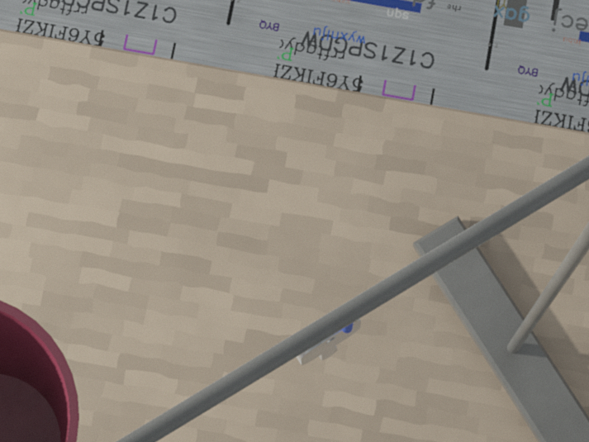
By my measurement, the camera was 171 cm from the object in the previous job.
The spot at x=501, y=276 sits 104 cm from the camera.
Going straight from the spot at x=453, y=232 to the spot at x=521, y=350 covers 8 cm.
